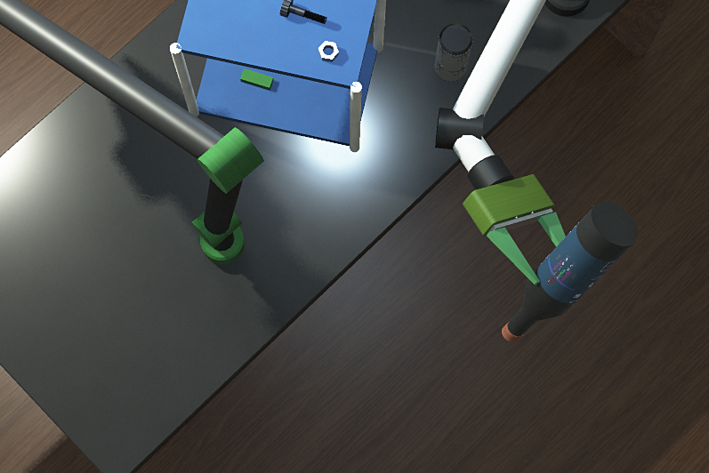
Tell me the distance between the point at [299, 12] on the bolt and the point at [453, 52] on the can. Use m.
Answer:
0.3
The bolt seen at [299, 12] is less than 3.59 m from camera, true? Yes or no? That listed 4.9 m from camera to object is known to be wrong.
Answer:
Yes.
